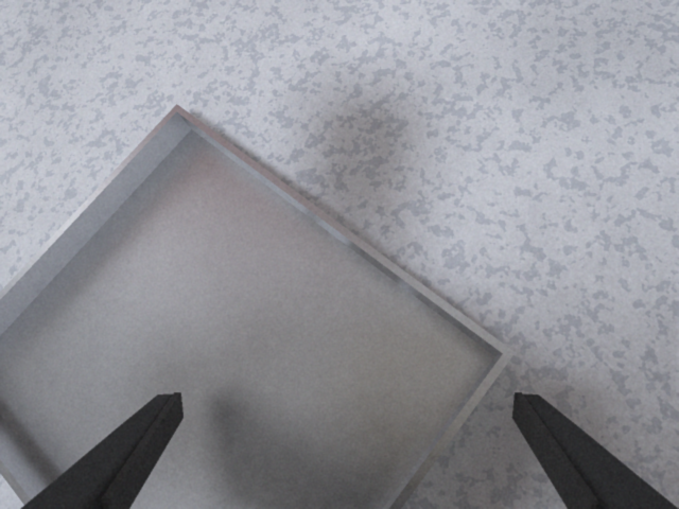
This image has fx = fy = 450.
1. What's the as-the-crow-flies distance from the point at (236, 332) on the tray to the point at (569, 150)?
11 centimeters or so.
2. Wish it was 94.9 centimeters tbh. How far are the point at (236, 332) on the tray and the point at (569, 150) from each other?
11 centimeters or so.
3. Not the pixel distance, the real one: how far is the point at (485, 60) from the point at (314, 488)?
That's roughly 13.6 centimeters.
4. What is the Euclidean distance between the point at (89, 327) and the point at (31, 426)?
Just about 3.1 centimeters.
